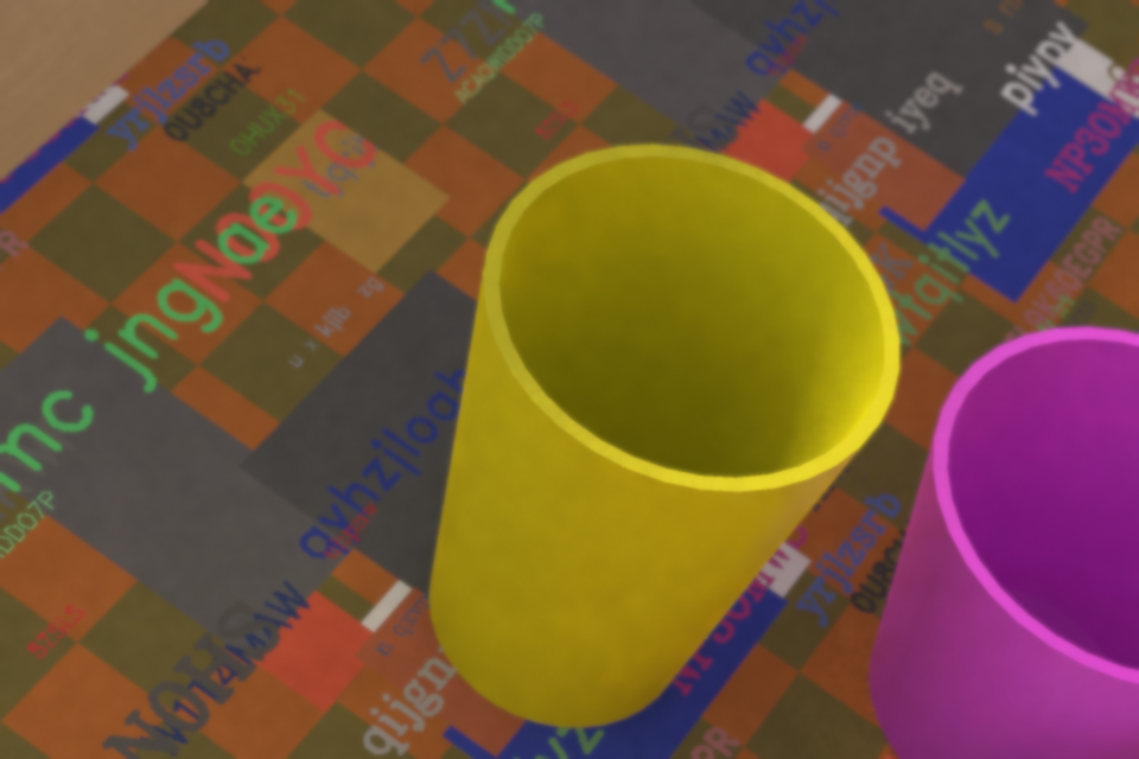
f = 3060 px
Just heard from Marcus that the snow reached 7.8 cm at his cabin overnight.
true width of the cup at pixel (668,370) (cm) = 7.6
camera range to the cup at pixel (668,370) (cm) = 63.5
